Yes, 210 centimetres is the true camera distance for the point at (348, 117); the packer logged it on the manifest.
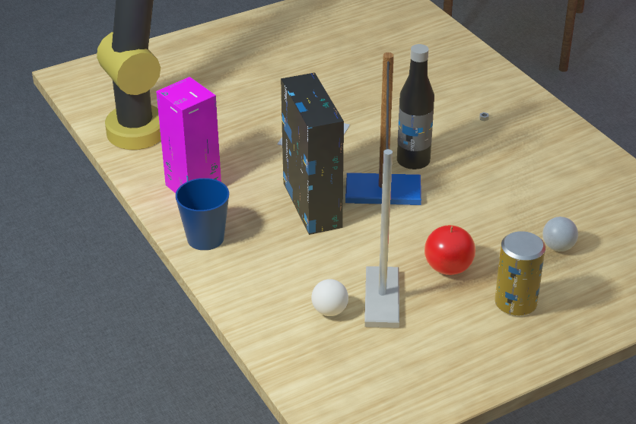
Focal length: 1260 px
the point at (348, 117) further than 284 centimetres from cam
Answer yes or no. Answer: no
